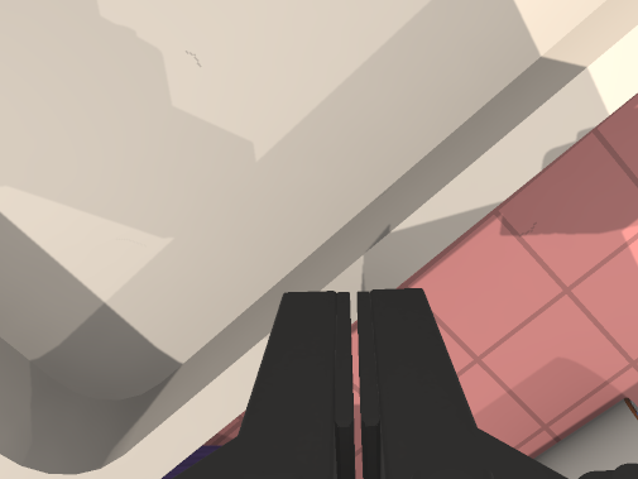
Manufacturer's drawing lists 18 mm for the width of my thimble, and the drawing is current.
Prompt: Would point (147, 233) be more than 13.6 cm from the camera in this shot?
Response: no

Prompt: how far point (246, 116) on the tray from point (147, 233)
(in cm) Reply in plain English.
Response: The distance is about 3 cm.

